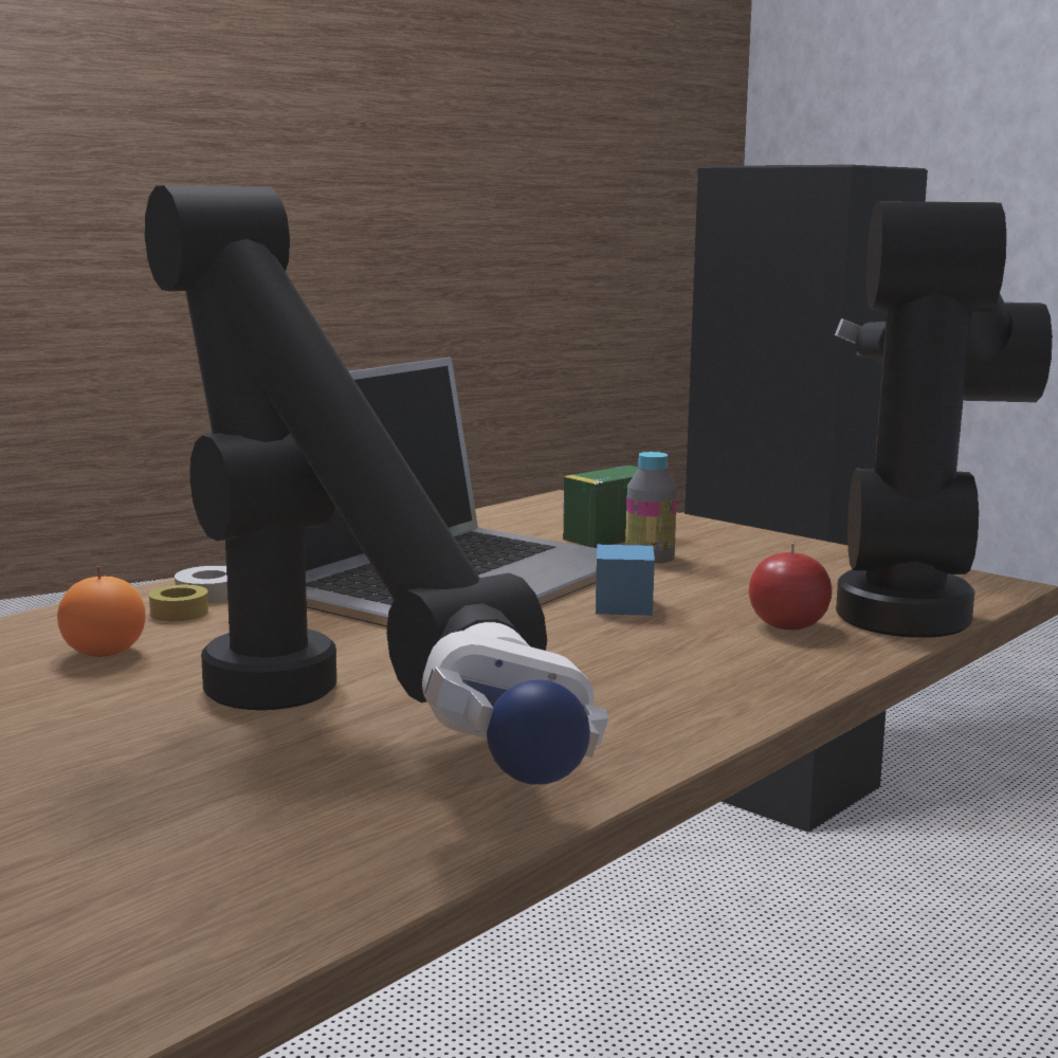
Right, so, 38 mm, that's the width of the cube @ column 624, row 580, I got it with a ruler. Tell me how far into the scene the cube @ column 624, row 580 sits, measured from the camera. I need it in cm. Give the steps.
Actual size ≈ 3.8 cm (from the question)
Edges: (596, 579), (653, 580)
Size in pixels = √((653 - 596)² + (580 - 579)²) = 57 px
Focal length ≈ 1360 px
Distance = focal length · actual size / size in pixels = 1360 · 3.8 / 57 = 90.7 cm
